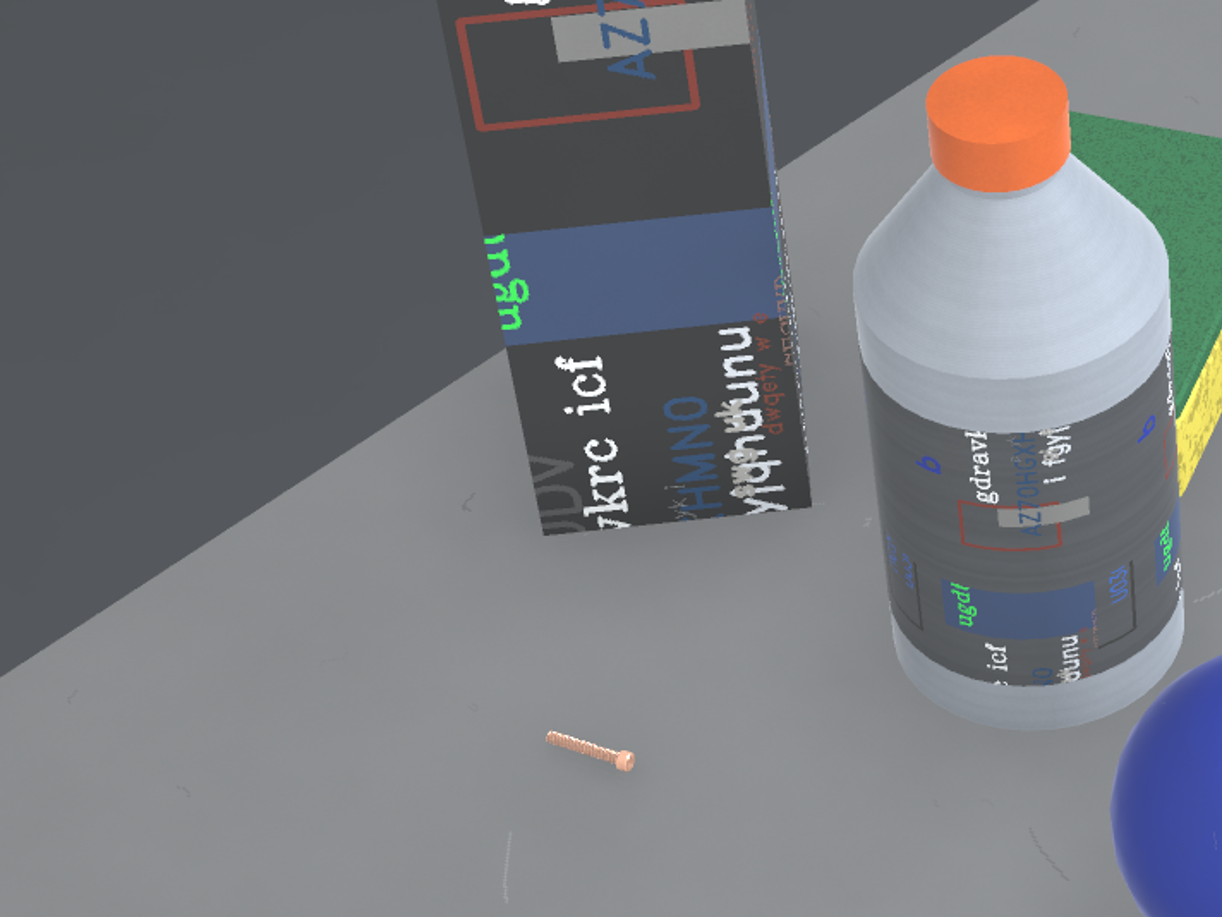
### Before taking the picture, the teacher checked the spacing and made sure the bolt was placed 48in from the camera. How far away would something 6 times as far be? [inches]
288in

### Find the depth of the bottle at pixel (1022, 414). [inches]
44.6in

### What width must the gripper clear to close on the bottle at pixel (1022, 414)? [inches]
3.4in

